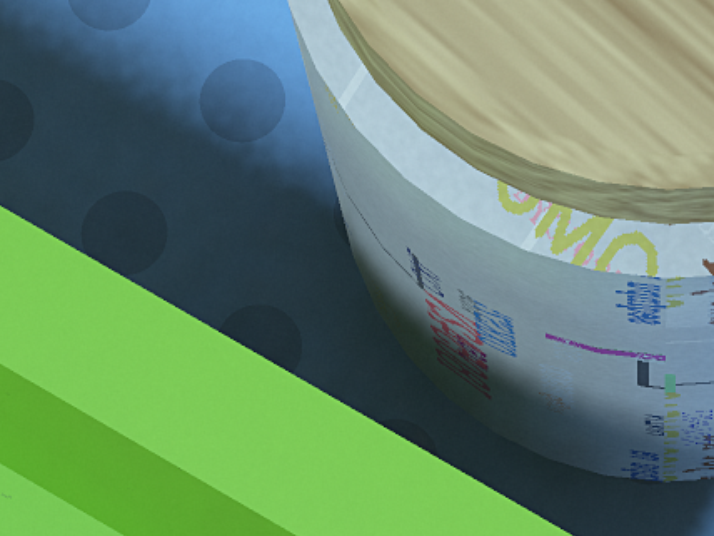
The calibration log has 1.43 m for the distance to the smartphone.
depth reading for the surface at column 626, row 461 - 0.45 m
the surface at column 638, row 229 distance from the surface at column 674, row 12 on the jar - 0.02 m
